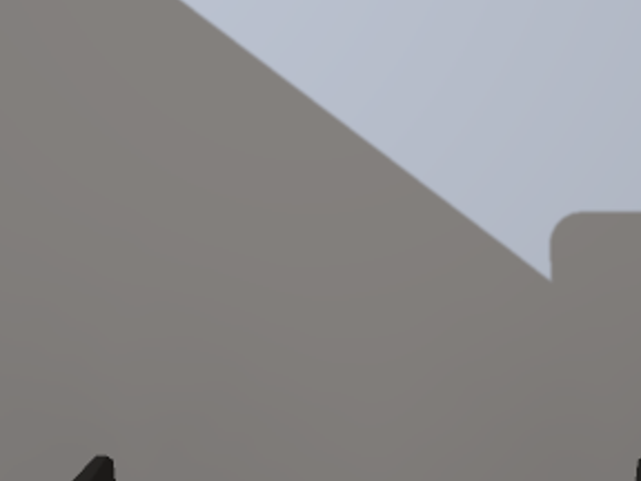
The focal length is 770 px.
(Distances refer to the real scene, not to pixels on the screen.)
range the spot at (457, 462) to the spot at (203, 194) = 5.9 centimetres
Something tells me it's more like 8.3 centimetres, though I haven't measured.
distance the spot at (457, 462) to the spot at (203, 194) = 5.9 centimetres
